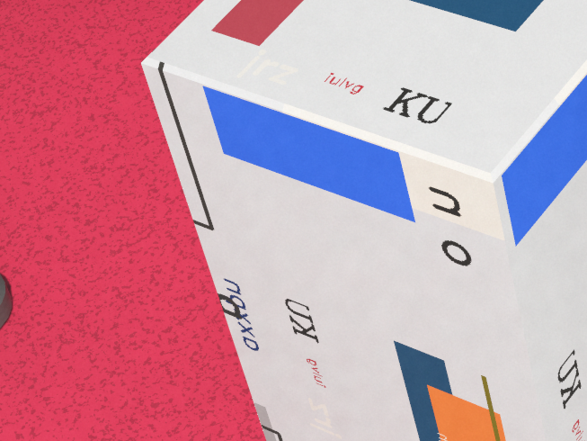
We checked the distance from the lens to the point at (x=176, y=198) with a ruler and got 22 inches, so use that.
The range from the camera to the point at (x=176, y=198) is 22 inches.
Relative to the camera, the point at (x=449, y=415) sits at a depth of 14.2 inches.
